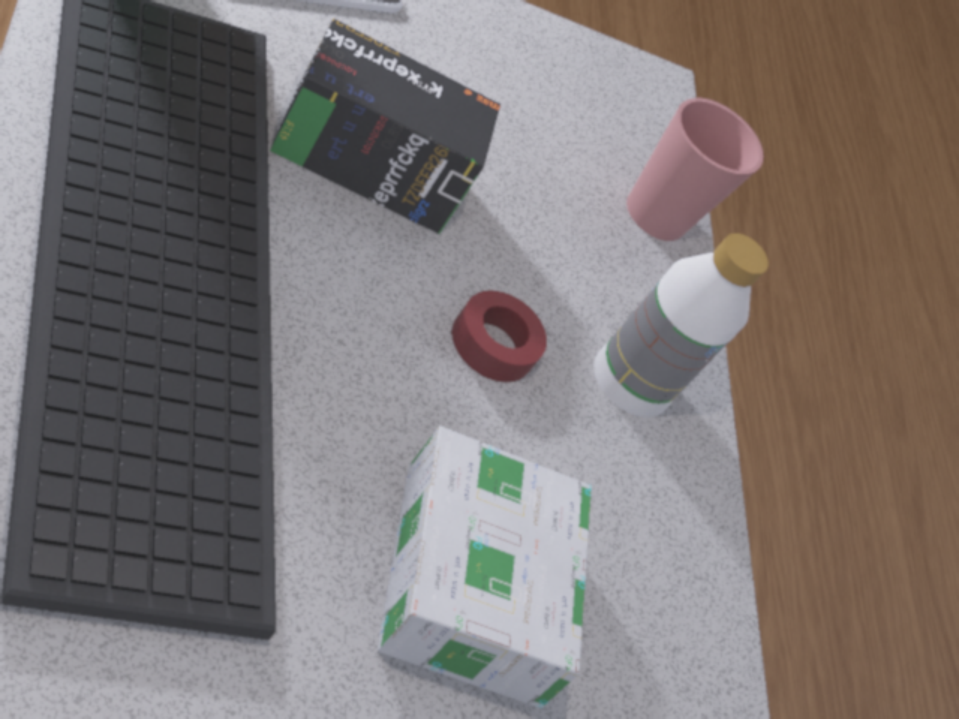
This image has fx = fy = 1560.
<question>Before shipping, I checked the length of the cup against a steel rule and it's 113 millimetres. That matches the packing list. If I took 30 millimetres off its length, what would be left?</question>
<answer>83 millimetres</answer>
